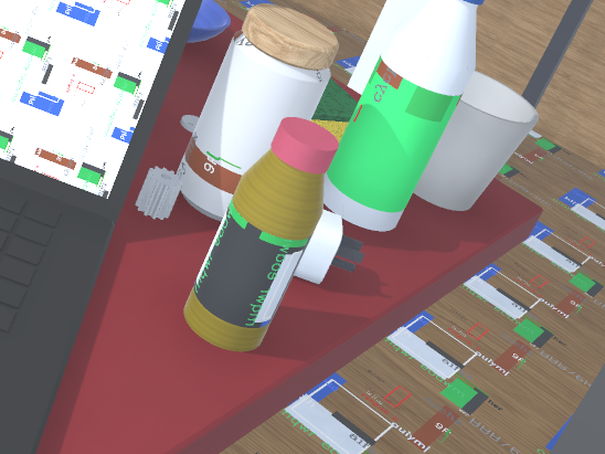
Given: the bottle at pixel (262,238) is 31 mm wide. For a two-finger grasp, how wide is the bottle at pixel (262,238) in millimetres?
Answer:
31 mm
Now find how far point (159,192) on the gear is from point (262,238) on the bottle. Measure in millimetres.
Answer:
about 90 mm
